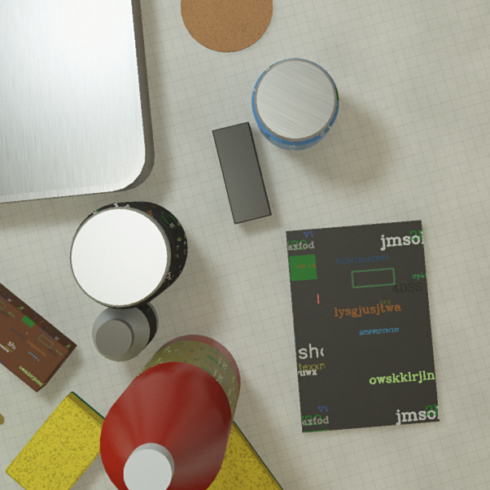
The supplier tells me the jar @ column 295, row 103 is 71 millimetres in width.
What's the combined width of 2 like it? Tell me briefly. Going by the figure you gave, it's 142 millimetres.
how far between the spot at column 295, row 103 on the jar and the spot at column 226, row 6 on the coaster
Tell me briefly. I get 176 millimetres.
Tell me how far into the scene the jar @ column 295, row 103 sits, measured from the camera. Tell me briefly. It's 850 millimetres away.
